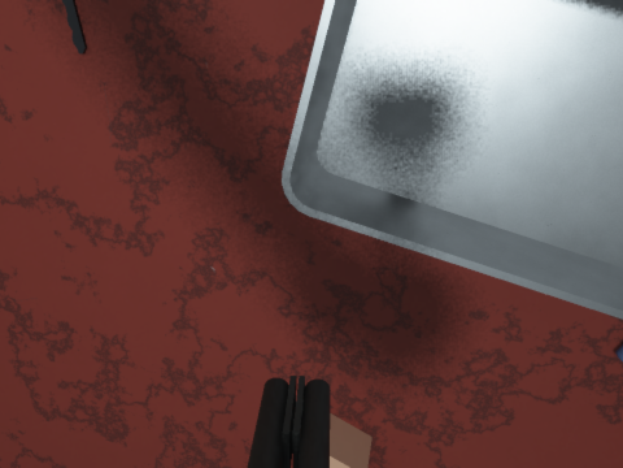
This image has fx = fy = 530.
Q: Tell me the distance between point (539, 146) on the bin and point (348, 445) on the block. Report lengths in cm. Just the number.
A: 21.9
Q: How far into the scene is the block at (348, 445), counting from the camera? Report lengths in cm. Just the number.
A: 34.9
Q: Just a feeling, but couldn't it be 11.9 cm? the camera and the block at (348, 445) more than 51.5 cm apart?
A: no
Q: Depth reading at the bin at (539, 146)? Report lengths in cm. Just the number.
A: 27.5
